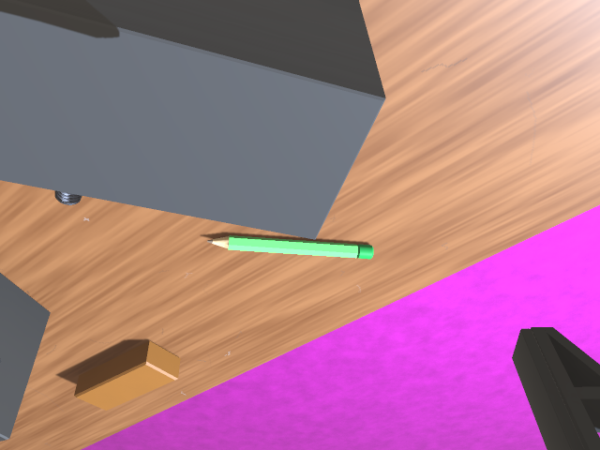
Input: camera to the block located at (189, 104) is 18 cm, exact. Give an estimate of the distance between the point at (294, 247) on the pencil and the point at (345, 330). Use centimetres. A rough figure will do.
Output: 173 cm
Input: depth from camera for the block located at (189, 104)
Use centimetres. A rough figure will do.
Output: 18 cm
